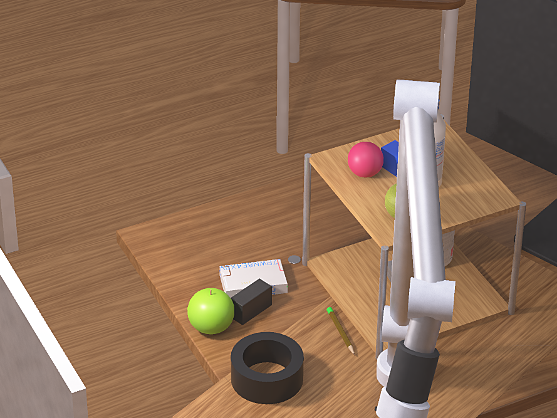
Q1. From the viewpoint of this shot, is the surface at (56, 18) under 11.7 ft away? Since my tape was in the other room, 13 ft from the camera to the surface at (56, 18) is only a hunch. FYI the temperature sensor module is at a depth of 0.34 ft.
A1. no

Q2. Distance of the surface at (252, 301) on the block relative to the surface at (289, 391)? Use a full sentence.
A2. Taking depth into account, the surface at (252, 301) on the block and the surface at (289, 391) are 0.6 ft apart.

